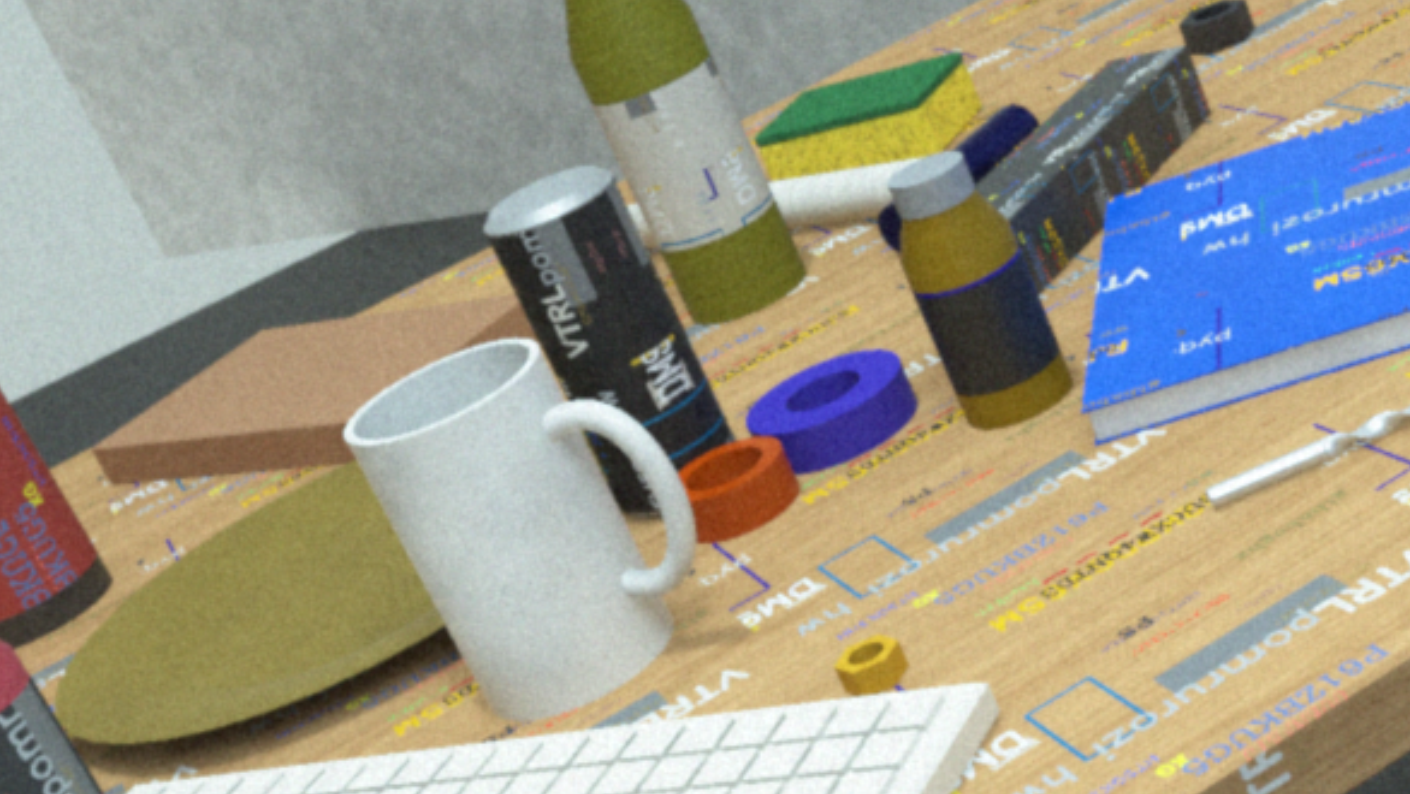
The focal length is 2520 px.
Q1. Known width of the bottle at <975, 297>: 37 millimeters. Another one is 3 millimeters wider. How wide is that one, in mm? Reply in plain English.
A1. That would be 40 millimeters.

